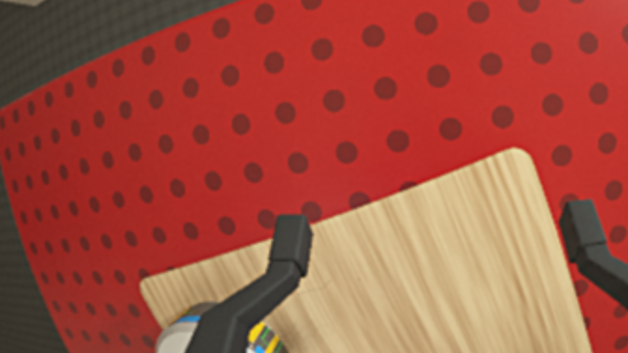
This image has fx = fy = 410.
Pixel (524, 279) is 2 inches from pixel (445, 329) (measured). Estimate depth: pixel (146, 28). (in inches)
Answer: Around 38 inches
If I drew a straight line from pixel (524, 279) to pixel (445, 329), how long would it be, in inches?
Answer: 2 inches
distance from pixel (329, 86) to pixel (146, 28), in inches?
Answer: Around 38 inches
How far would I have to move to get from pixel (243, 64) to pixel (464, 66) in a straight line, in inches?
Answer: Around 4 inches
